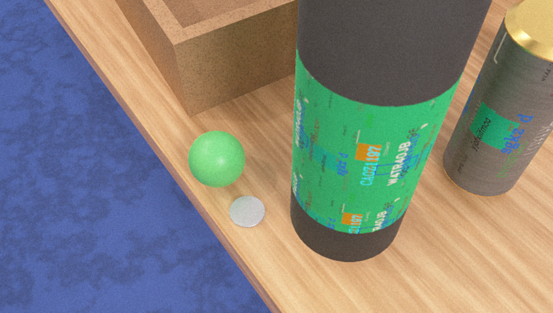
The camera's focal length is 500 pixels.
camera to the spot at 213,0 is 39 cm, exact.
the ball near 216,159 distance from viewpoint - 26.7 cm
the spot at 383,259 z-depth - 26.4 cm
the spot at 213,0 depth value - 39 cm
